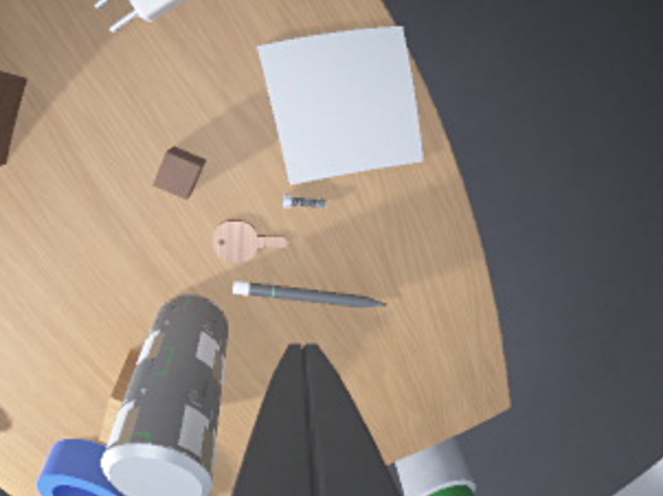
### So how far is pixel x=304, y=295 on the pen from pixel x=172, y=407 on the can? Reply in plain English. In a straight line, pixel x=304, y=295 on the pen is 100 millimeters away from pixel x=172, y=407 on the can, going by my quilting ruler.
From pixel x=304, y=295 on the pen to pixel x=172, y=407 on the can it is 100 millimeters.

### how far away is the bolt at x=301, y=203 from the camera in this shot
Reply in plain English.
The range from the camera to the bolt at x=301, y=203 is 188 millimeters.

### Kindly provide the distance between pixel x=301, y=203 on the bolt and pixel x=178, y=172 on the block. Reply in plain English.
From pixel x=301, y=203 on the bolt to pixel x=178, y=172 on the block it is 62 millimeters.

